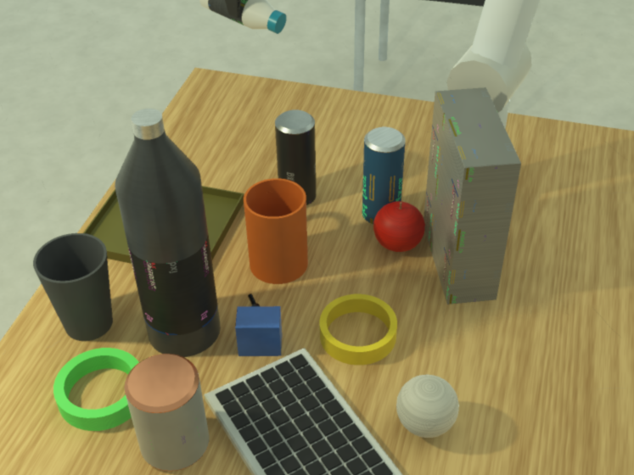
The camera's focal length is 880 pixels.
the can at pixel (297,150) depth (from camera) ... 116 centimetres
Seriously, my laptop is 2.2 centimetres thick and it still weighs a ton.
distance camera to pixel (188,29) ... 305 centimetres
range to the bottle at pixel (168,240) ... 91 centimetres
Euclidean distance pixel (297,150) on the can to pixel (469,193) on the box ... 28 centimetres
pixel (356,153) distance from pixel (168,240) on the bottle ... 48 centimetres
